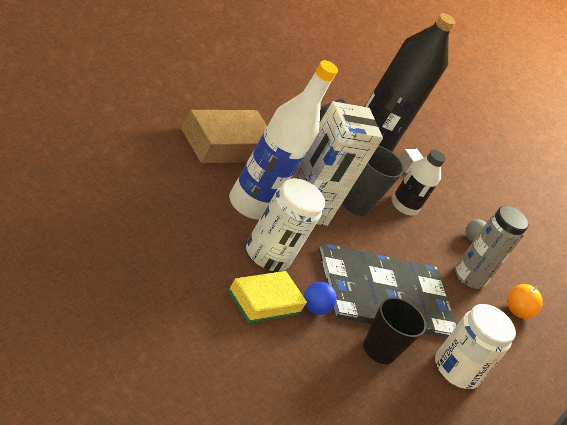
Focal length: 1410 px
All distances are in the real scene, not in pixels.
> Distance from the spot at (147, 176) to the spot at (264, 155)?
20 cm
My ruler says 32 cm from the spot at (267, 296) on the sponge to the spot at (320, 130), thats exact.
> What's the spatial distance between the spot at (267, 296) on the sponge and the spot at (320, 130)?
32 cm
